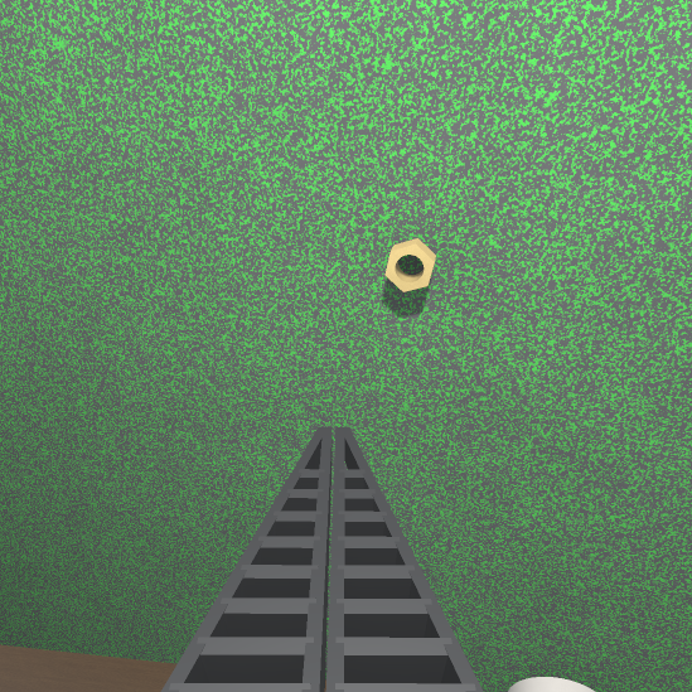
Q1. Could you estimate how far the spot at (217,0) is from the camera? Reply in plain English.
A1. Seen from the camera, the spot at (217,0) lies at a depth of 24 centimetres.

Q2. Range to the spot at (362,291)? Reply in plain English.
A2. Measured from the camera, the spot at (362,291) is 29 centimetres away.

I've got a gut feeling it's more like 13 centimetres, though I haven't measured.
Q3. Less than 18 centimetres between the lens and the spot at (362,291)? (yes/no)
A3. No.

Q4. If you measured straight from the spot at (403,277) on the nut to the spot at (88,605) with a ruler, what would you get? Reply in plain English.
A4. The direct distance between the spot at (403,277) on the nut and the spot at (88,605) works out to 58 centimetres.

